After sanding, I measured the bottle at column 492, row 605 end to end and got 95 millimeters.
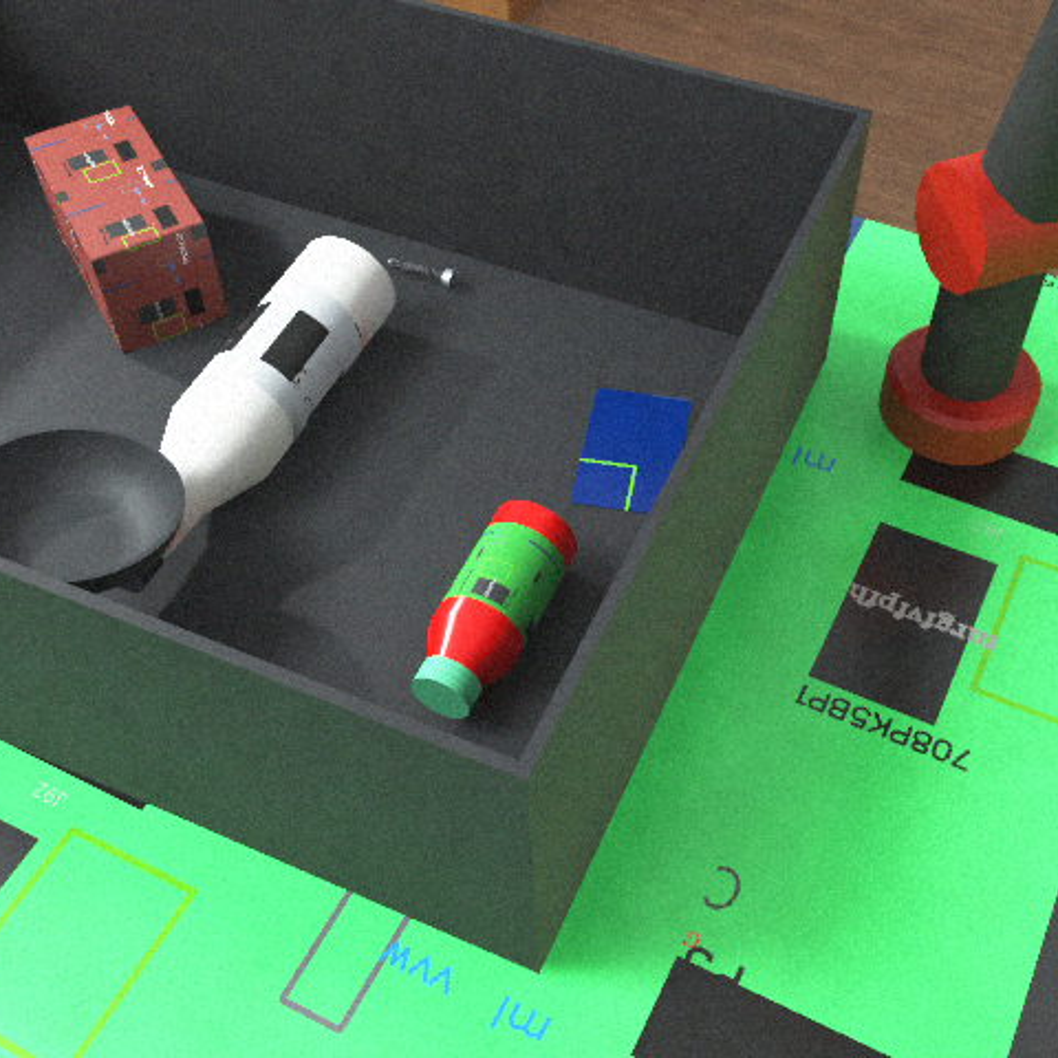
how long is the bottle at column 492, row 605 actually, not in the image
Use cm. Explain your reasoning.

True span ~ 9.5 cm (your figure)
So the length is 9.5 cm.
